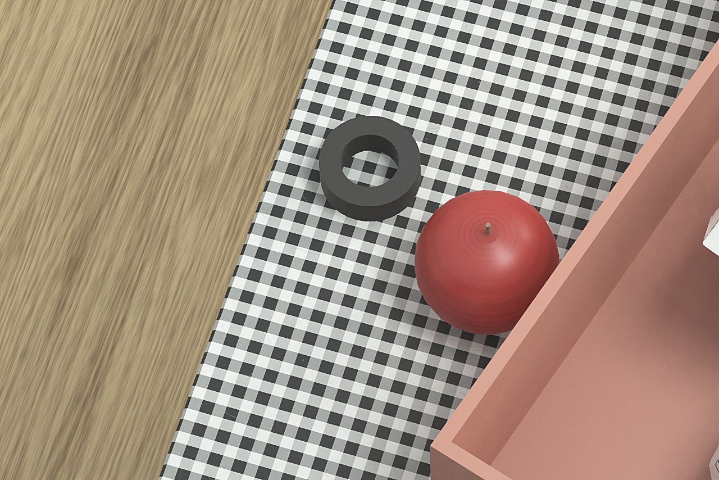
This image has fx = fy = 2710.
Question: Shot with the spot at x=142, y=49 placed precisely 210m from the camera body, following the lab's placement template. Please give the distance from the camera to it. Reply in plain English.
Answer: About 2.22m, going by the photo. Is 210m a typo?

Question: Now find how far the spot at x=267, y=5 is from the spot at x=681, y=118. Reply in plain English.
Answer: It comes to 0.91m.

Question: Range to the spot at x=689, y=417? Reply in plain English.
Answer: It's 1.42m away.

